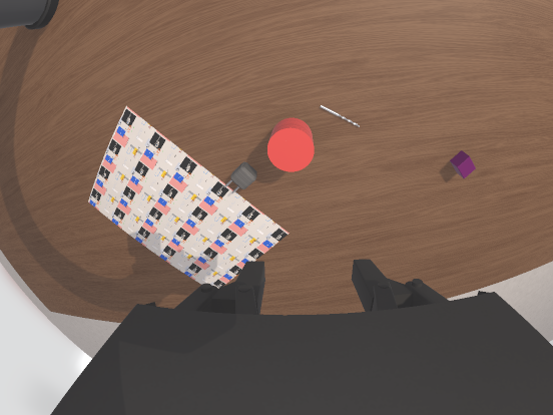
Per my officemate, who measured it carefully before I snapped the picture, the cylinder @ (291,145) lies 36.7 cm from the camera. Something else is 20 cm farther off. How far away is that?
56.7 cm
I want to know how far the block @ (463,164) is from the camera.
38.2 cm
